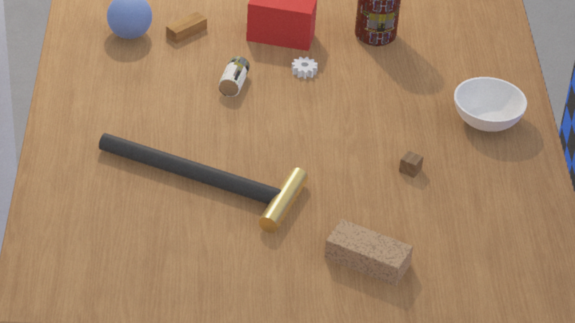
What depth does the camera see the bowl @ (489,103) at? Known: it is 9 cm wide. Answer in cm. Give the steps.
Real size: about 9.0 cm (given)
Edges: (455, 104), (526, 104)
Apparent size = 526 - 455 = 71 px
Focal length: about 1410 px
Depth = focal length * real size / apparent size = 1410 * 9.0 / 71 = 178.7 cm
